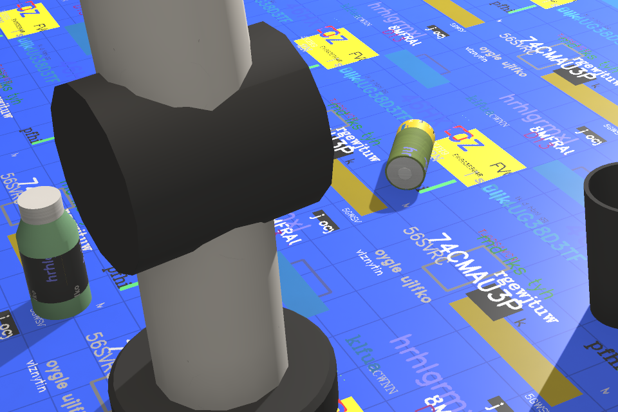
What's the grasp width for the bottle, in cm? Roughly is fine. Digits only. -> 4
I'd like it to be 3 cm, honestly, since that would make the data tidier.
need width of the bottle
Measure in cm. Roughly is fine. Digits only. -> 4
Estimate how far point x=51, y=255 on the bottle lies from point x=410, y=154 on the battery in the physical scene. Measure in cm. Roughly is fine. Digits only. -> 30
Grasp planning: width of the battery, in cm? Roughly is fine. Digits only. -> 3
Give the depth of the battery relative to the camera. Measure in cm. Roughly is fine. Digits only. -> 96
